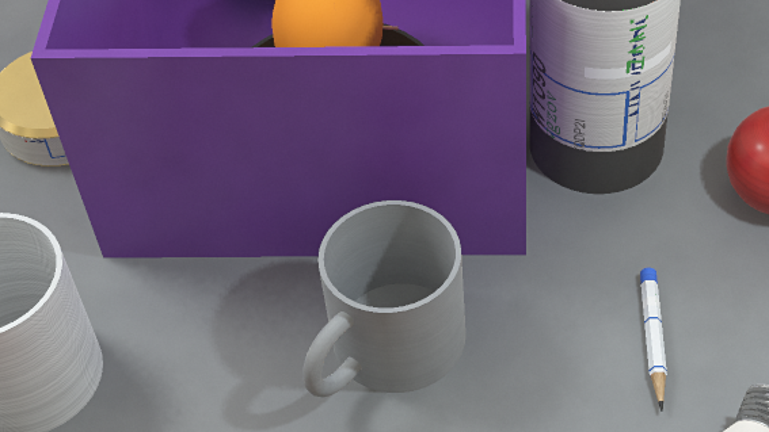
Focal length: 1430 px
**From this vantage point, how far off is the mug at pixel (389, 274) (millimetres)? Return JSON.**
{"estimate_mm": 847}

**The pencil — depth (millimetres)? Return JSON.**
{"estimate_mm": 822}

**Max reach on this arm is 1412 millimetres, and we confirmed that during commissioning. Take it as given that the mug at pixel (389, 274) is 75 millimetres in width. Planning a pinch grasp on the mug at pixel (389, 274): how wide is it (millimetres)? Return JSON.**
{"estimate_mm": 75}

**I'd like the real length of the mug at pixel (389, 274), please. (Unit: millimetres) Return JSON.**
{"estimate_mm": 106}

